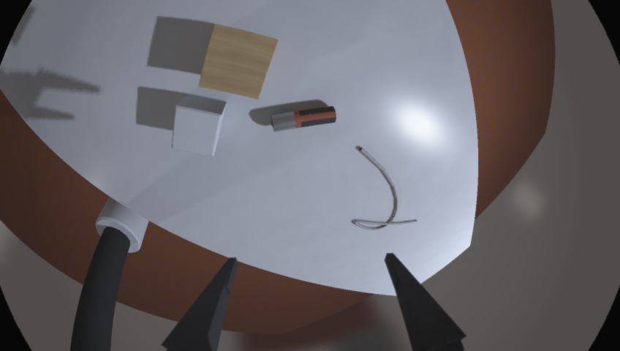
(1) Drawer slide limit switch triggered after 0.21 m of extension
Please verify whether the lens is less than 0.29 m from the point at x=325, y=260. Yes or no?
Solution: no
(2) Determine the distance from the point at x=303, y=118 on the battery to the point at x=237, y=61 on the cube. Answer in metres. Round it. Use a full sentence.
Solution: Measured point to point, the point at x=303, y=118 on the battery and the point at x=237, y=61 on the cube are 0.09 m apart.
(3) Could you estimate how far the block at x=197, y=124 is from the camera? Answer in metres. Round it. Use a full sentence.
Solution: The distance between the lens and the block at x=197, y=124 is 0.15 m.
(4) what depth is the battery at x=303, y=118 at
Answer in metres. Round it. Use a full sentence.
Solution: The camera sees the battery at x=303, y=118 at a depth of 0.2 m.
